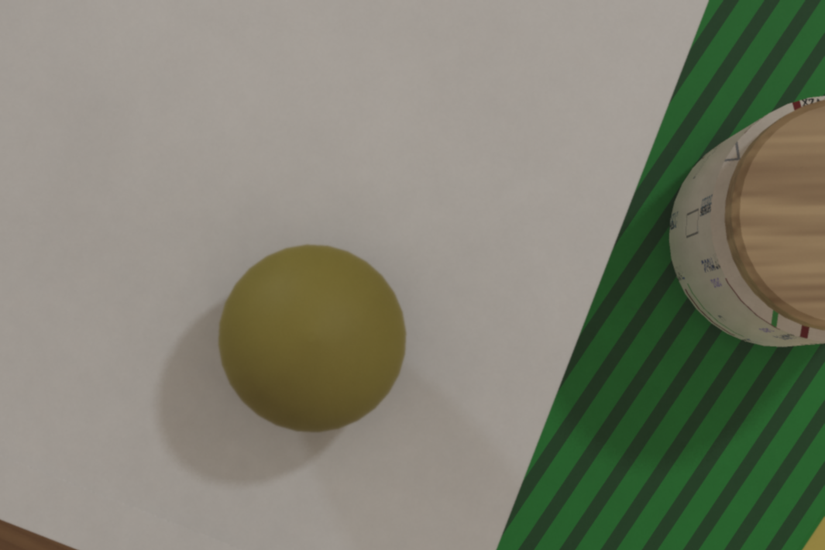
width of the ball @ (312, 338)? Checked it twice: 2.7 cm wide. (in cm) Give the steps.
Real size = 2.7 cm (as stated)
So the width is 2.7 cm.
